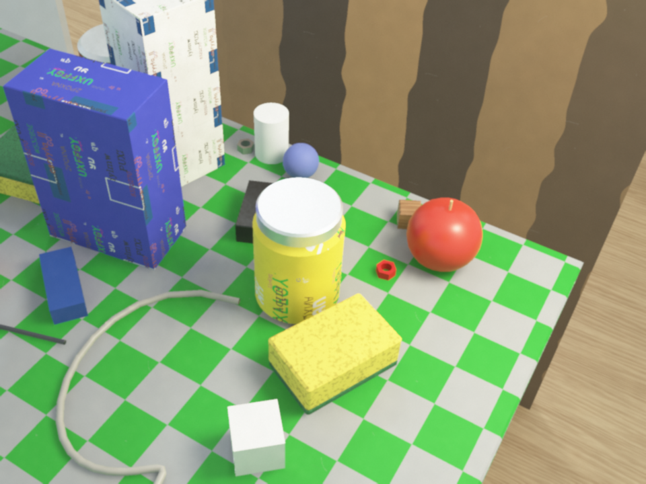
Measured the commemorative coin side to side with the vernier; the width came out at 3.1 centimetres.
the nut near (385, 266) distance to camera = 67.9 centimetres
